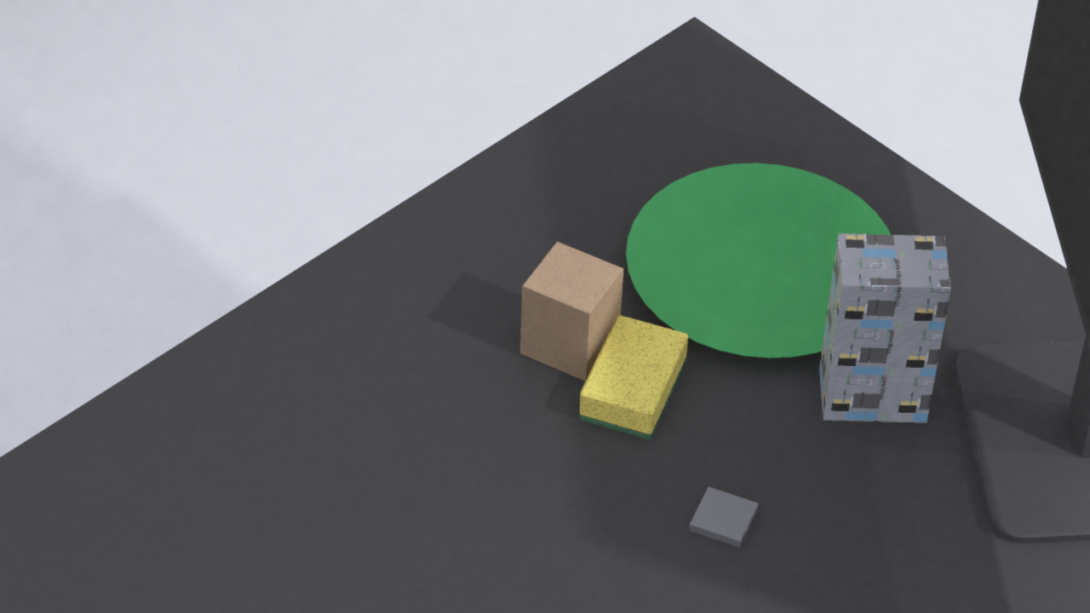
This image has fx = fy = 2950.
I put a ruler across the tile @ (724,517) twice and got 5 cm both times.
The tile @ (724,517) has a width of 5 cm.
